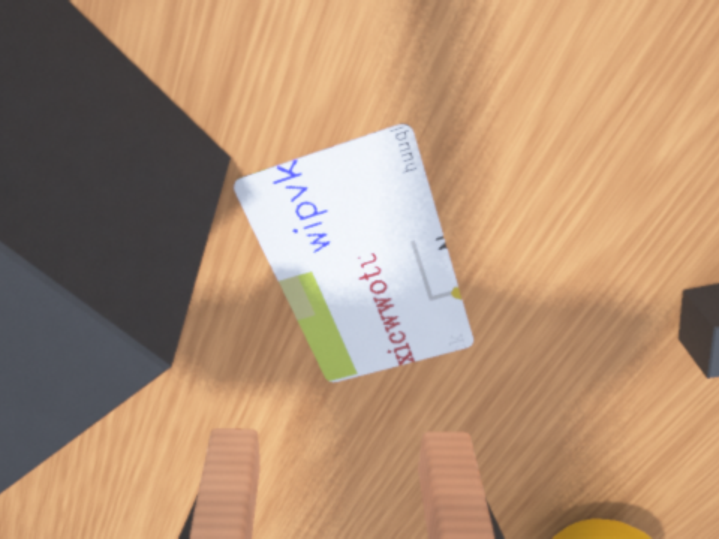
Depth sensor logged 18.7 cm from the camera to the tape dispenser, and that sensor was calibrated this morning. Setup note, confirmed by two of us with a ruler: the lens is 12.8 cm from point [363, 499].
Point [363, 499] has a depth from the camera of 12.8 cm.
